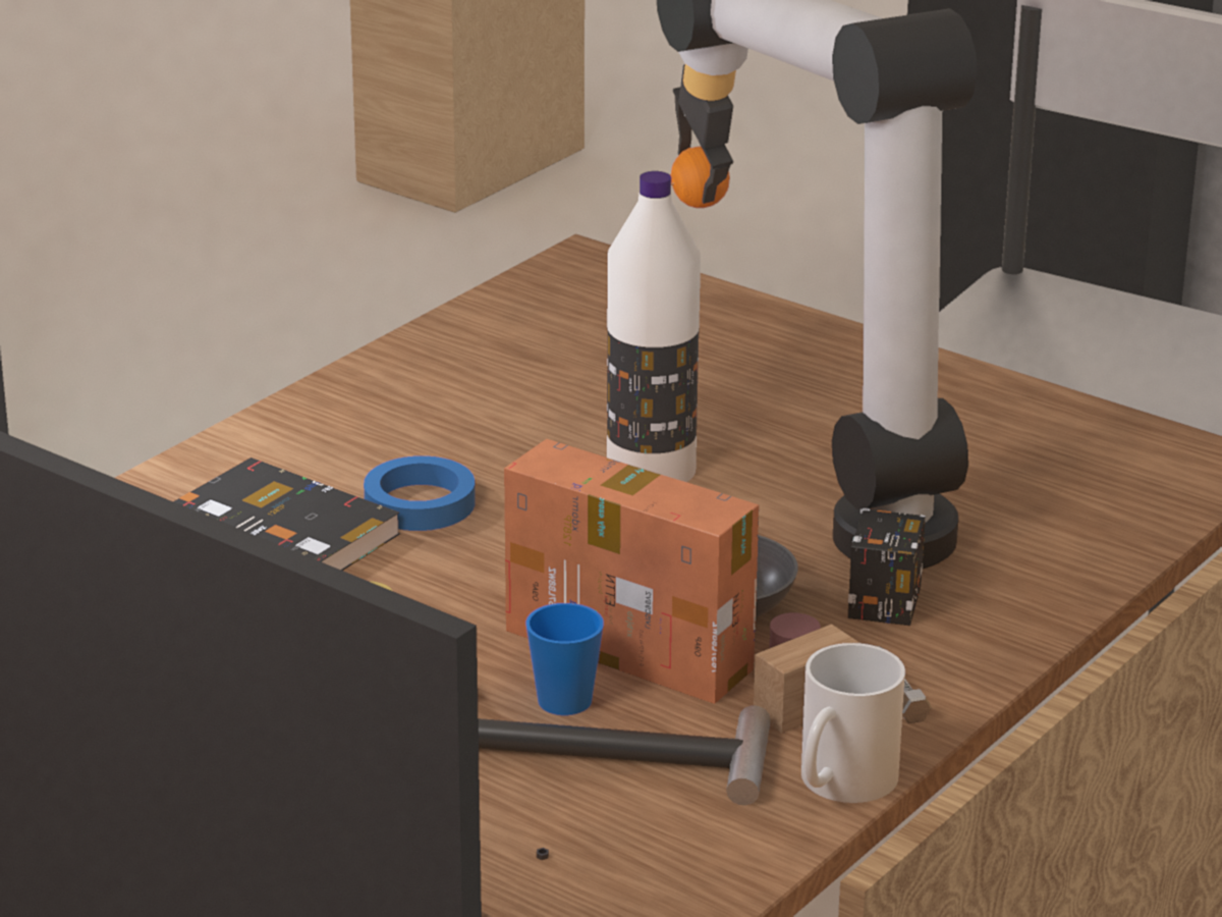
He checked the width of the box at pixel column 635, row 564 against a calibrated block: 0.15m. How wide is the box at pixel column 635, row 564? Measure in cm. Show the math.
Actual size ≈ 15.0 cm (from the question)
Answer: 15.0 cm
